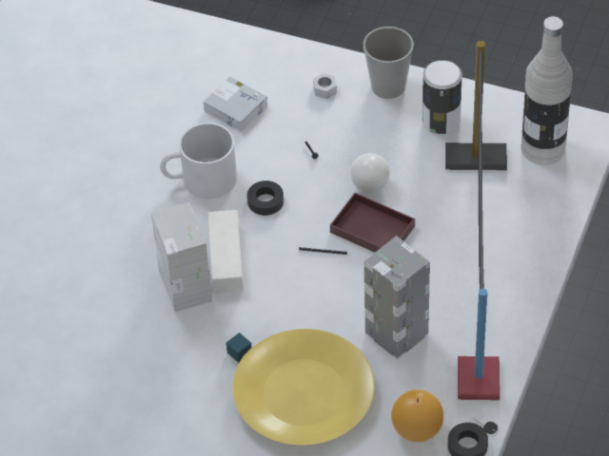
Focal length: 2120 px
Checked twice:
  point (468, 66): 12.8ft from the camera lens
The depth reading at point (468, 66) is 12.8ft.
